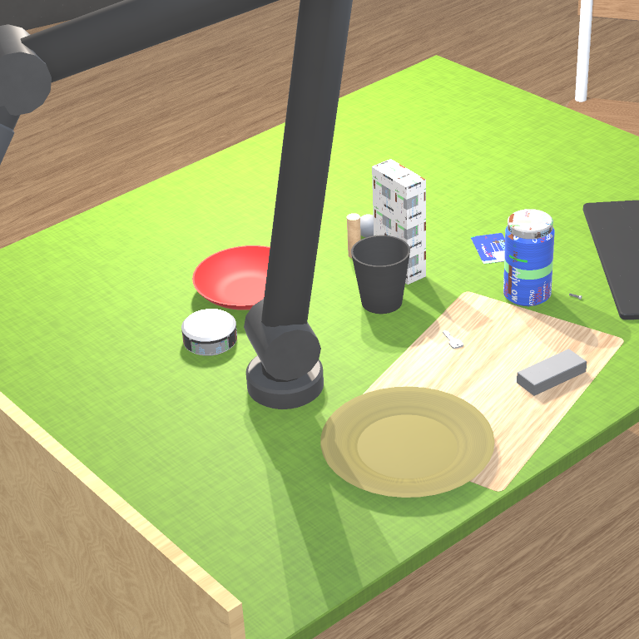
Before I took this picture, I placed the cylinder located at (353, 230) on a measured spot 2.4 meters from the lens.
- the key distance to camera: 2.21 meters
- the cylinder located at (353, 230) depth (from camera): 2.4 meters
